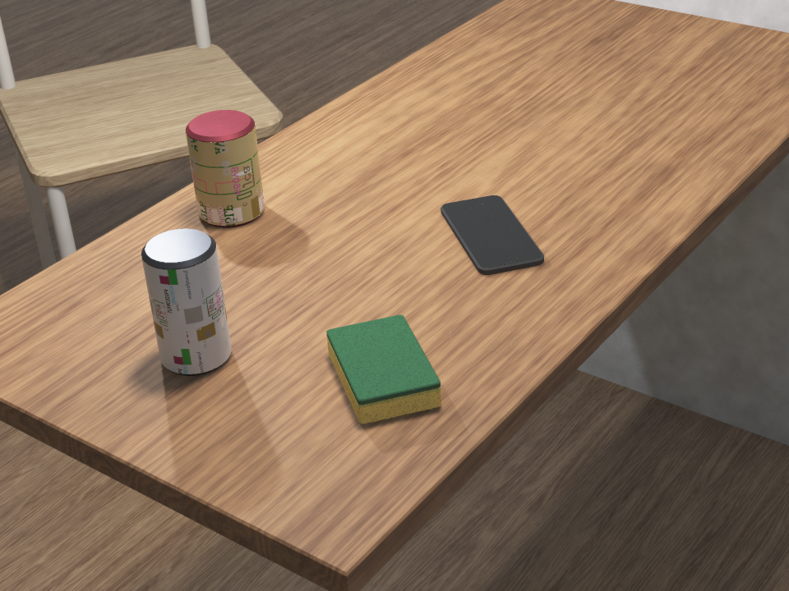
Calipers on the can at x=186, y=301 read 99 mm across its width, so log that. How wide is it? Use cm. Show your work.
Physical size ≈ 9.9 cm (as stated)
There's nothing to calculate: the width is 9.9 cm.
